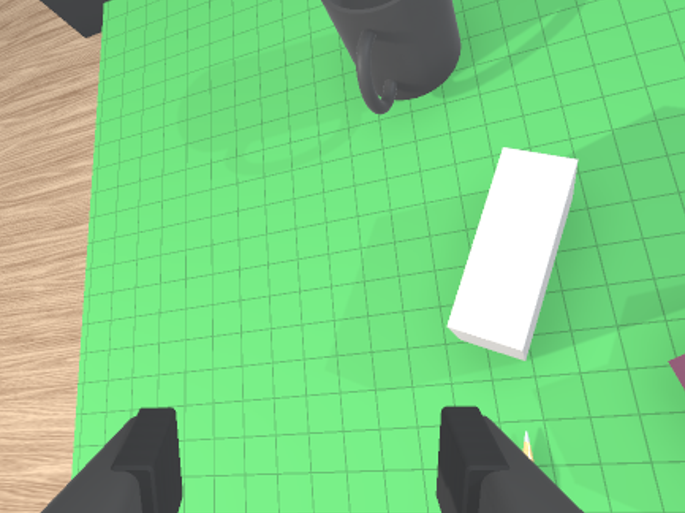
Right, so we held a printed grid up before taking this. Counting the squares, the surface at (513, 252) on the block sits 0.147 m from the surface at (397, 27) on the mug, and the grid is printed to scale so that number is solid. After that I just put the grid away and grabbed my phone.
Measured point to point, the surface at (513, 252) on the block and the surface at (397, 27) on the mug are 0.147 m apart.
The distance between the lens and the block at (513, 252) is 0.3 m.
